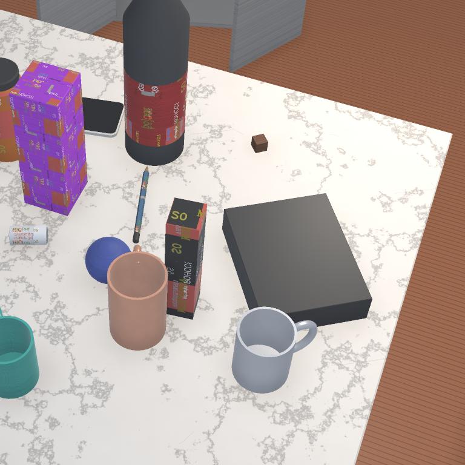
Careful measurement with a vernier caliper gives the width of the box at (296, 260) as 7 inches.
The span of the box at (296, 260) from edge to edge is 7 inches.
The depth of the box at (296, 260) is 57 inches.
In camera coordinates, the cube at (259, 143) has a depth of 65 inches.
